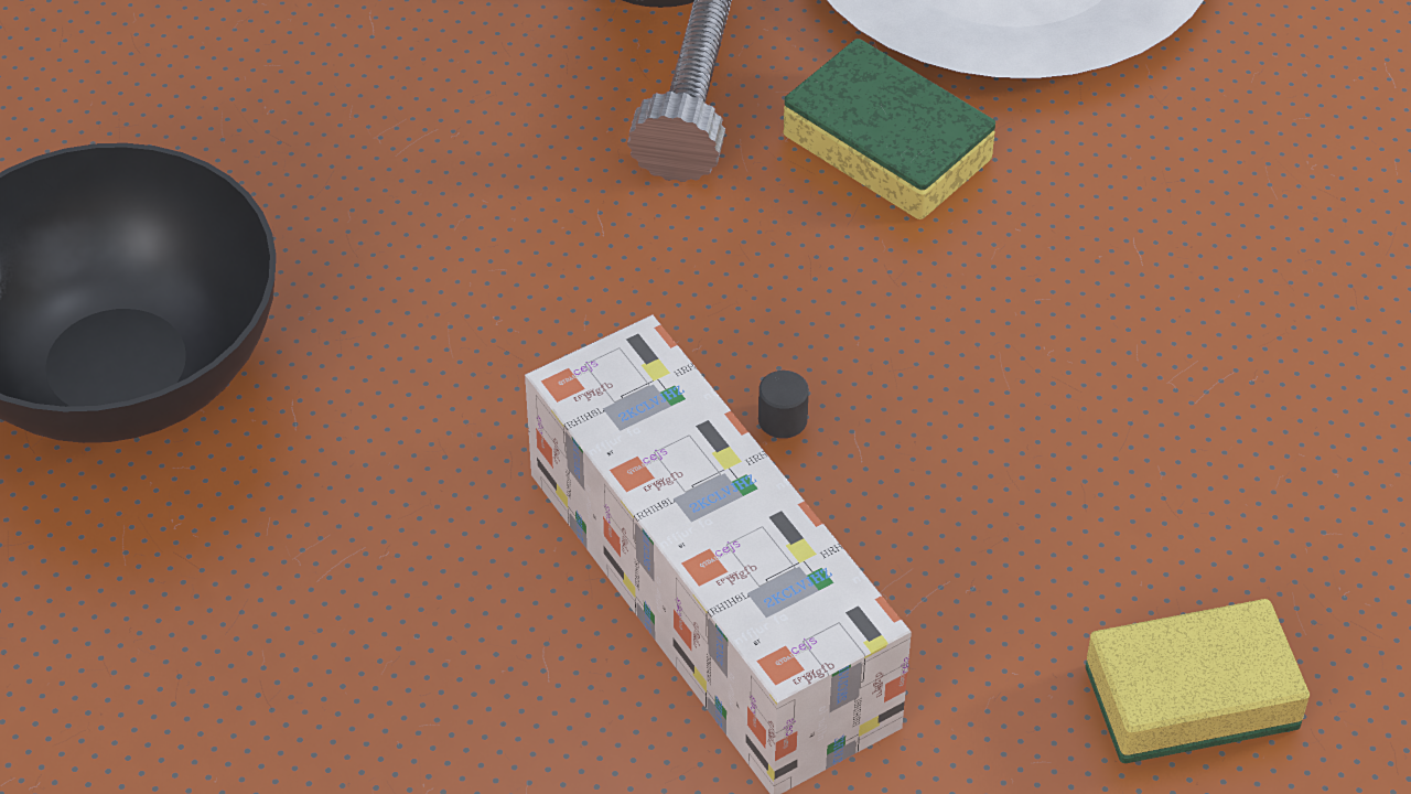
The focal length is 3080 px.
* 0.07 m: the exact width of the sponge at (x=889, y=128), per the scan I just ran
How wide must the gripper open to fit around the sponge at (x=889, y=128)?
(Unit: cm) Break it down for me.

Actual size ≈ 7.0 cm, as given
So the width is 7.0 cm.
